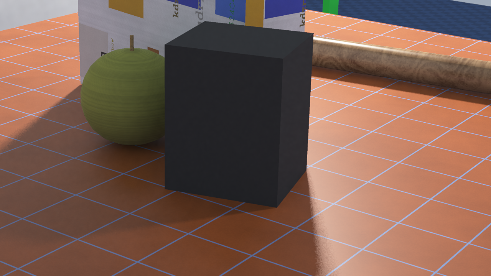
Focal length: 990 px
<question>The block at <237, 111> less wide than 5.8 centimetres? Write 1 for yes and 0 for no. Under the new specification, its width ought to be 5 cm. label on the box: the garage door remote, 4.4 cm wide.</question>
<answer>0</answer>
